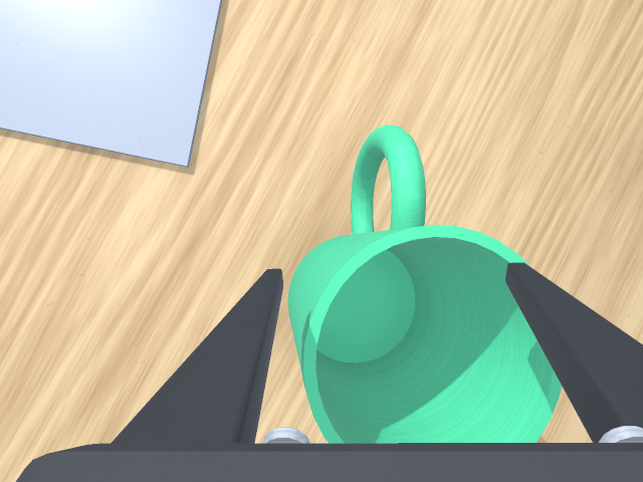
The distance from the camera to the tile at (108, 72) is 20.6 cm.
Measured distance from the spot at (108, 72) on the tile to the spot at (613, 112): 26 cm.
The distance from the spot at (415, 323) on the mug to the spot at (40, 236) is 18.3 cm.
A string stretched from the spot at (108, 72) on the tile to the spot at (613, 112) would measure 26 cm.
